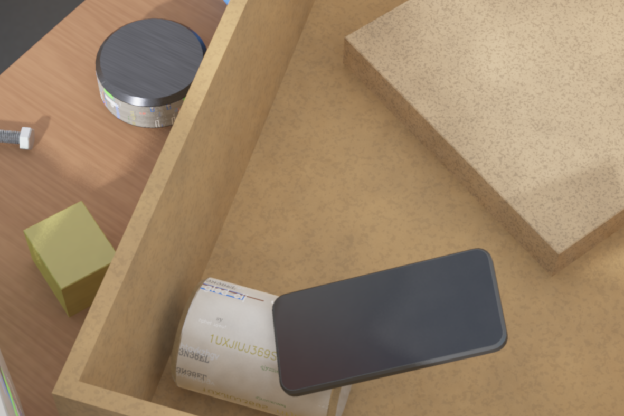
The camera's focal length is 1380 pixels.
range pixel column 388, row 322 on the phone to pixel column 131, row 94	29.7 cm.
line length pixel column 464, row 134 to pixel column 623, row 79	13.2 cm.
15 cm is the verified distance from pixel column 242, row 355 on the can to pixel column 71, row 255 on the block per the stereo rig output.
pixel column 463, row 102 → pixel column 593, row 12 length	13.6 cm.
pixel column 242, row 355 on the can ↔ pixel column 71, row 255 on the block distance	15 cm.
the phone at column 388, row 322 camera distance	82 cm.
